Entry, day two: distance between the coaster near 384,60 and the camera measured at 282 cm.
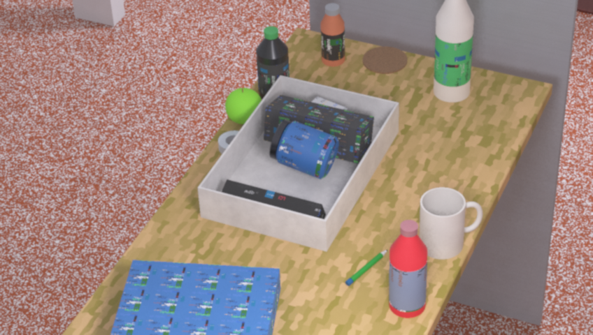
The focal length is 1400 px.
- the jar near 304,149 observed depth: 246 cm
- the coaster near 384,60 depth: 282 cm
